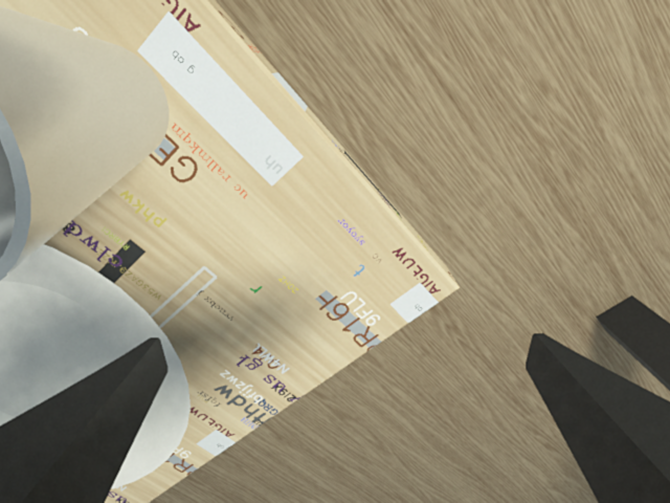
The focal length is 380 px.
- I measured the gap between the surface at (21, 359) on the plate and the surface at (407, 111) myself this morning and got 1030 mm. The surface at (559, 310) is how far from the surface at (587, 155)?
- It comes to 559 mm.
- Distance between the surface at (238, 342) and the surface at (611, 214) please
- 1366 mm
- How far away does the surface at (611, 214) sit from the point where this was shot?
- Depth: 1226 mm.
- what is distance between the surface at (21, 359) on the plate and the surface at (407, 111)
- That's given as 1030 mm.
